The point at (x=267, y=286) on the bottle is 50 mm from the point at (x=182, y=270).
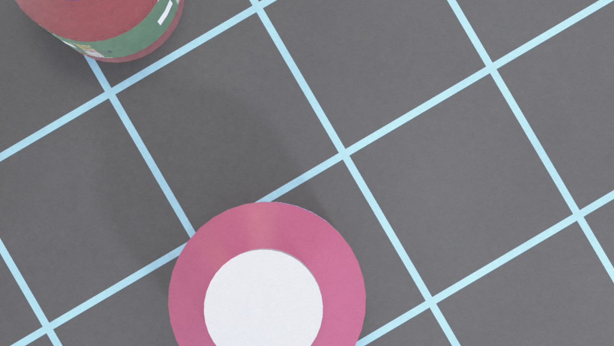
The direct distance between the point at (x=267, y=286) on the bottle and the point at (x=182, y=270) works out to 50 mm.
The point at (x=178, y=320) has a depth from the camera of 507 mm.
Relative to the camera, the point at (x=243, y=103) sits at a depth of 616 mm.
